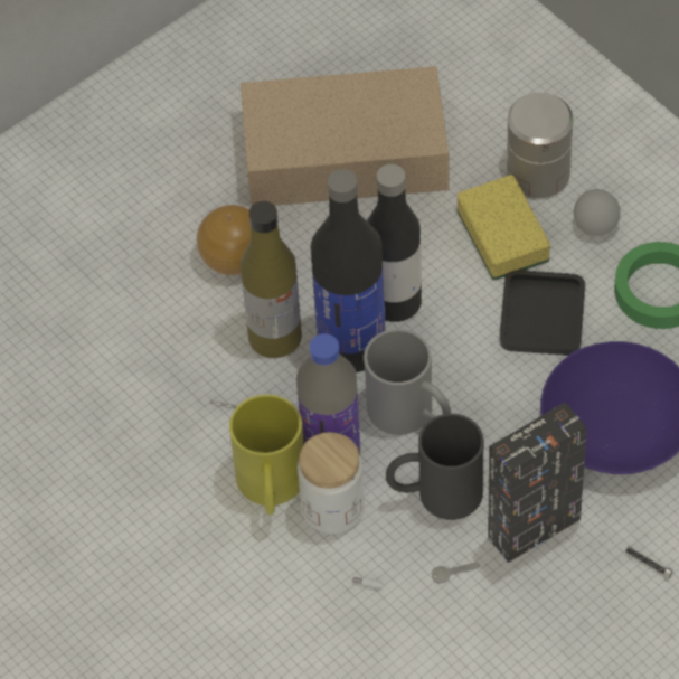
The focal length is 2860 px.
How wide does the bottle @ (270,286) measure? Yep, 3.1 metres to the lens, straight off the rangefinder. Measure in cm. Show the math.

Depth ≈ 310.0 cm (given)
Endpoints: (241, 282), (297, 277)
Apparent span = √((297 - 241)² + (282 - 277)²) = 56 px
Actual span = depth · apparent span / focal length = 310.0 · 56 / 2860 = 6.1 cm
